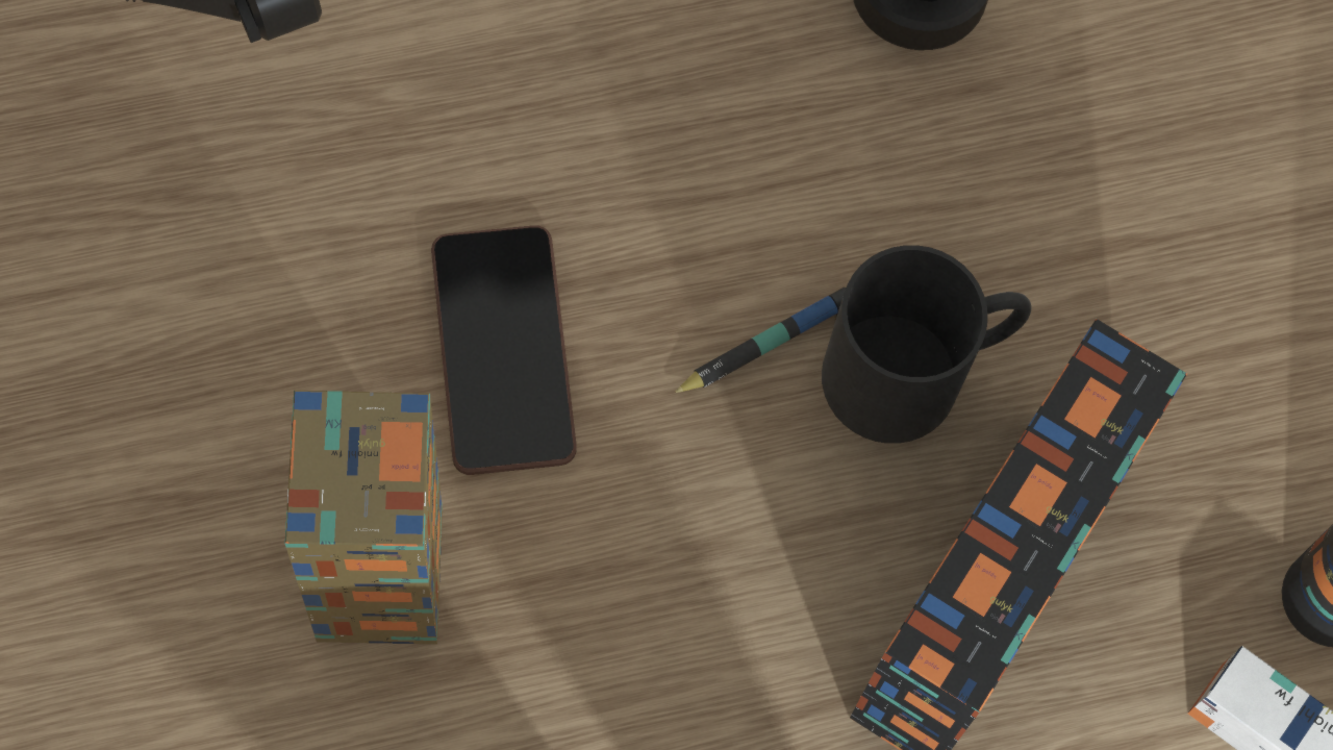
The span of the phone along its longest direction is 0.15 m.
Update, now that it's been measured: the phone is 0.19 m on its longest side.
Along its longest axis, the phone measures 0.19 m.
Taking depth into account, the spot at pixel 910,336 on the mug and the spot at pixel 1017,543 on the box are 0.3 m apart.
